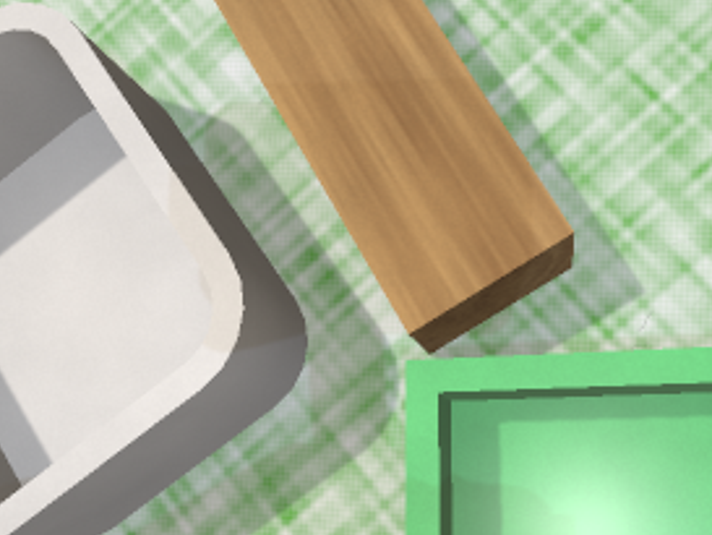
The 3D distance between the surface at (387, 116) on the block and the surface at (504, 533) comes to 0.095 m.
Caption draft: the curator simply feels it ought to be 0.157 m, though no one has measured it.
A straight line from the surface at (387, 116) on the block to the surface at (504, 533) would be 0.095 m long.
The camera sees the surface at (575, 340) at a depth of 0.146 m.
